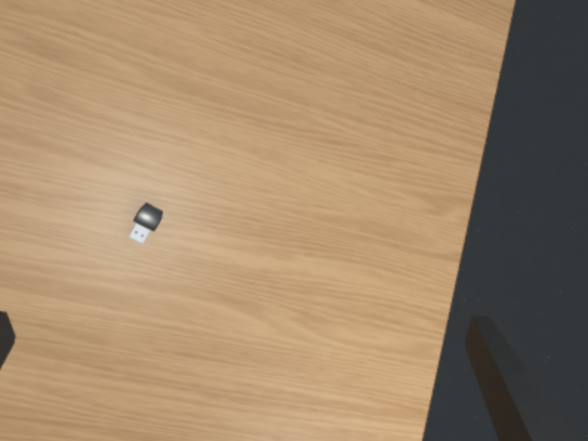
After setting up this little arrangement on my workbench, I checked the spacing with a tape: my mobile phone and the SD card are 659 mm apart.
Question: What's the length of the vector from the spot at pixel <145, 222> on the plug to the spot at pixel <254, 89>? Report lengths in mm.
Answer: 139 mm

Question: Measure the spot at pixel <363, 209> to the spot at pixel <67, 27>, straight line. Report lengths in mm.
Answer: 277 mm

